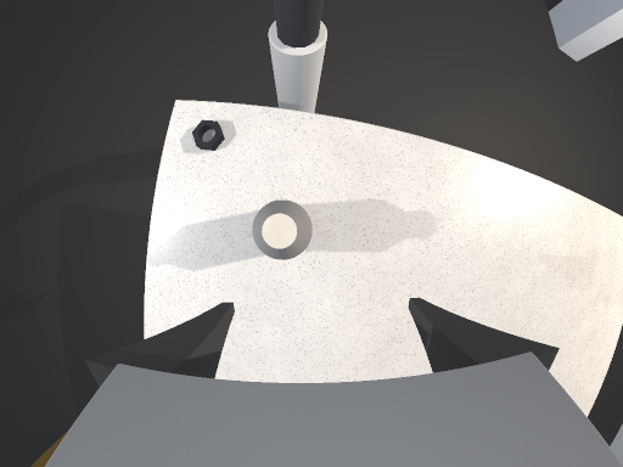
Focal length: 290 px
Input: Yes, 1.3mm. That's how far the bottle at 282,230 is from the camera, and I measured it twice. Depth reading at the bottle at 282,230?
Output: Roughly 242mm. The 1.3mm figure must have the wrong number or unit.
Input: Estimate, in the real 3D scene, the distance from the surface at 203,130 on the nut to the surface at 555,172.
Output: Roughly 1846mm.
